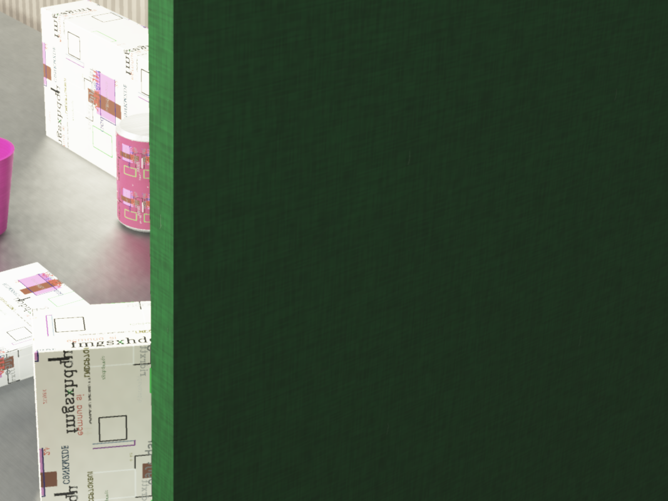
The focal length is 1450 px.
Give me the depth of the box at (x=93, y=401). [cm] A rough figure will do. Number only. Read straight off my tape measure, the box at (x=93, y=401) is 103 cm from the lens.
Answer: 103
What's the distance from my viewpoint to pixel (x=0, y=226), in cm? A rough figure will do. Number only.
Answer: 151
